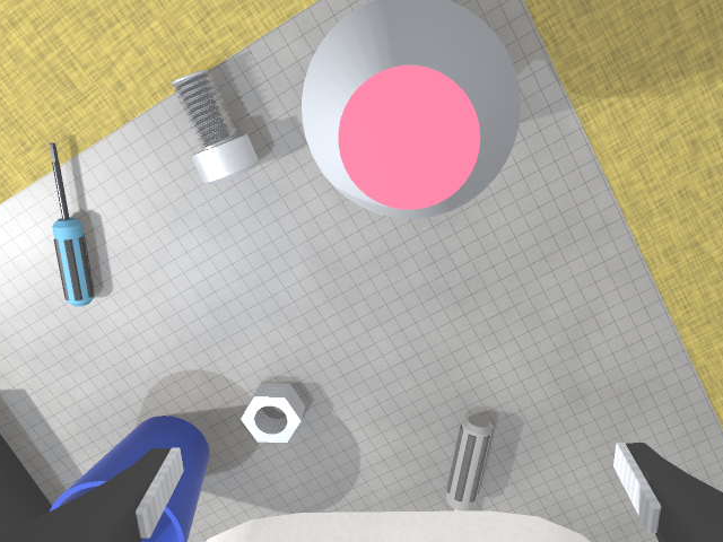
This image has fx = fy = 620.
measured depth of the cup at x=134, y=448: 0.363 m
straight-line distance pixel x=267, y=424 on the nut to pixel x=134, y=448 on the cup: 0.077 m
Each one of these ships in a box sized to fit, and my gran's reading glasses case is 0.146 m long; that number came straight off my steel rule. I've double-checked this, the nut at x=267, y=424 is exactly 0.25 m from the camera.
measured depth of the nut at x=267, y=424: 0.25 m
